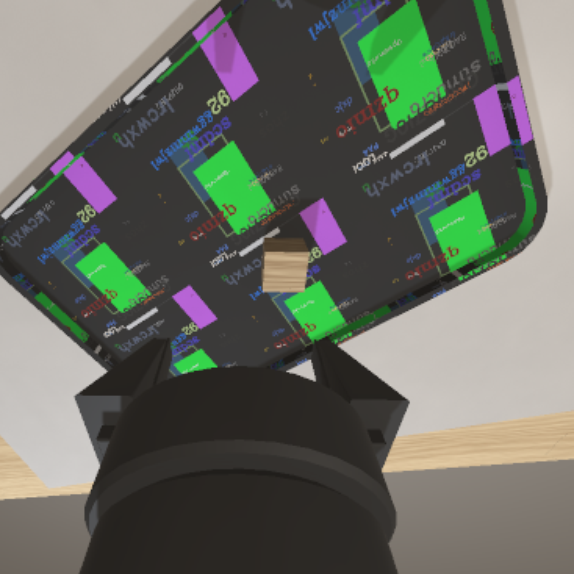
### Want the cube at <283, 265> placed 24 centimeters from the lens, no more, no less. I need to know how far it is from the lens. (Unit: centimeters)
approx. 21.4 centimeters

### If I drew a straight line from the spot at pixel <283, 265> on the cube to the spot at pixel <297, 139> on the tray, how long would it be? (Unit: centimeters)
approx. 7.1 centimeters

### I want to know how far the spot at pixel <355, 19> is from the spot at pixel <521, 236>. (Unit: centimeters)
approx. 16.1 centimeters

